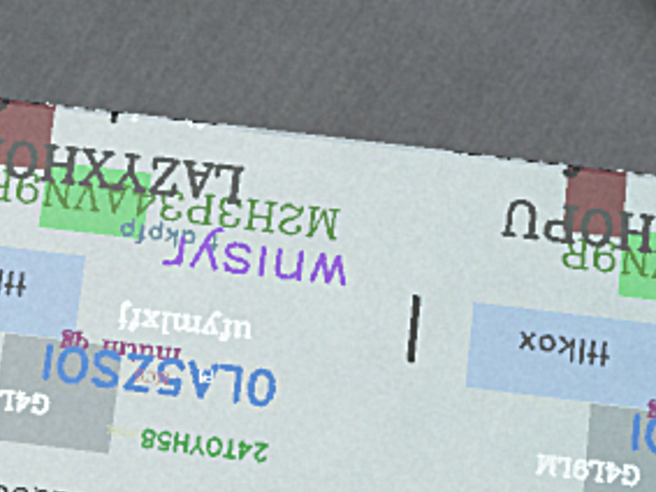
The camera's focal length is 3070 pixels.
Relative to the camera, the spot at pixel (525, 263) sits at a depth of 299 mm.
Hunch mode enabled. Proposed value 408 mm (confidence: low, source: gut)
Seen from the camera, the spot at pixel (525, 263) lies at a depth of 299 mm.
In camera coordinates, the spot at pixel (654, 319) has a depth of 298 mm.
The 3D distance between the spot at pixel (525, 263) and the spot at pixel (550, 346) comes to 9 mm.
